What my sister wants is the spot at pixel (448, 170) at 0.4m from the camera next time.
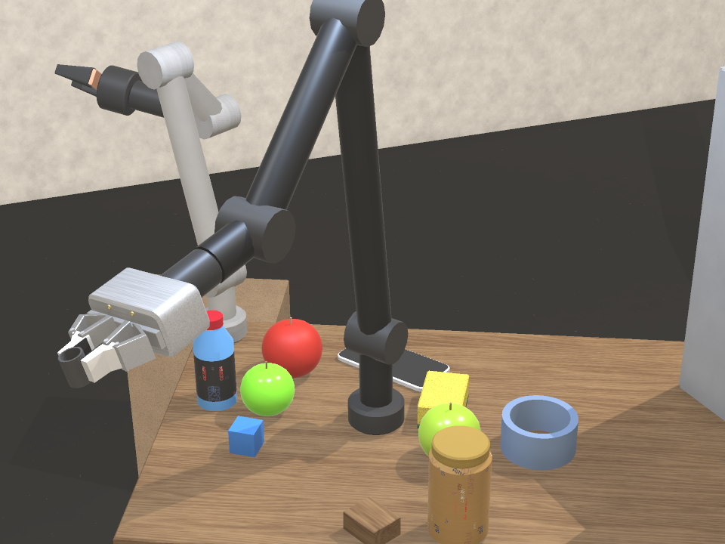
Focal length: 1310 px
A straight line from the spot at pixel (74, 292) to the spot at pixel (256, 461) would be 2.5m long.
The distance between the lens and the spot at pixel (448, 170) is 4.8m.
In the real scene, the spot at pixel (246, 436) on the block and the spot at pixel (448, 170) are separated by 3.2m, point to point.
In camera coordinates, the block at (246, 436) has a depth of 1.6m.
